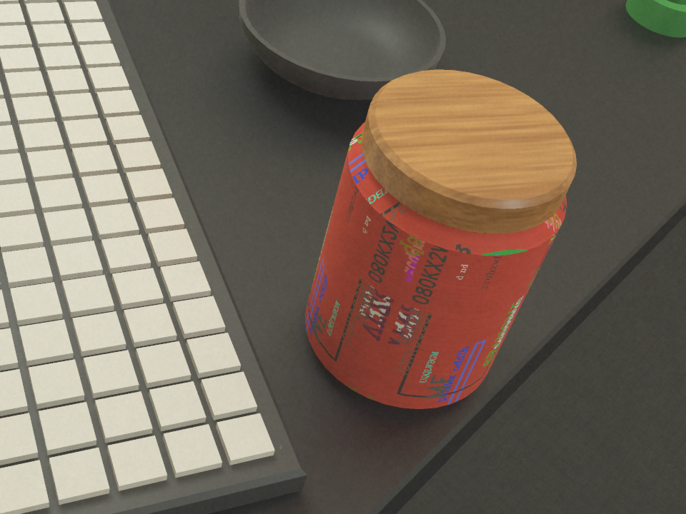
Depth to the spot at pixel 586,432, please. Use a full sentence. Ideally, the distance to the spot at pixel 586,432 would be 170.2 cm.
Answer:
The spot at pixel 586,432 has a depth from the camera of 160 cm.
